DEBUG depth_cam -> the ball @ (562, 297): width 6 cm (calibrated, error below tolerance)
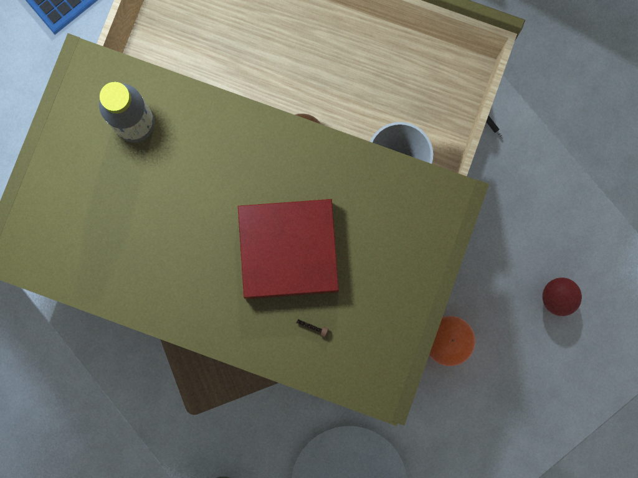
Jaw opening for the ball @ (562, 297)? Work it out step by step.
Physical size ≈ 6.0 cm, as given
No estimate is needed, so the answer is 6.0 cm.
